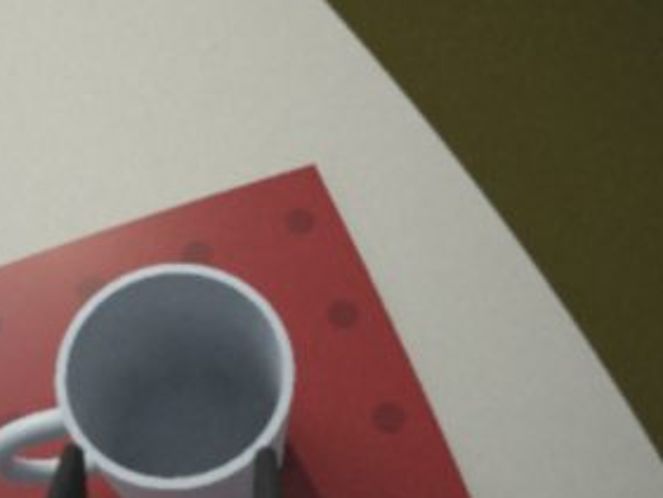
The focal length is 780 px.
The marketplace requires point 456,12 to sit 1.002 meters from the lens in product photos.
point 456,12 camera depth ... 1.551 meters
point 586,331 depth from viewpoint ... 1.224 meters
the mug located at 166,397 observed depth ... 0.313 meters
